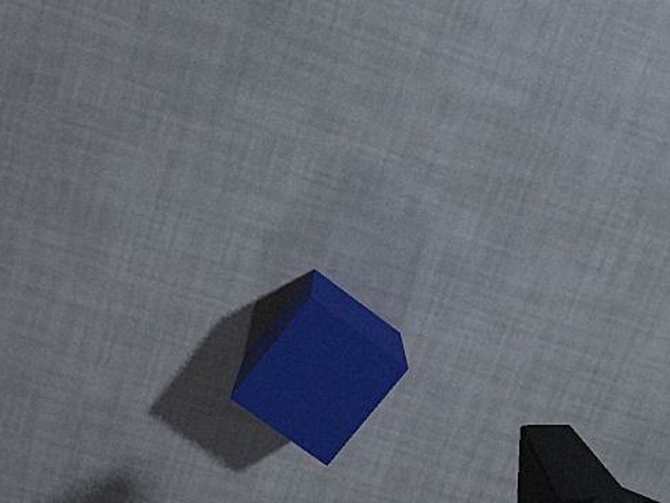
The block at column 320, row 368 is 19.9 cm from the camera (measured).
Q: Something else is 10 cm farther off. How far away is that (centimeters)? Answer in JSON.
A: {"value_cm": 29.9}
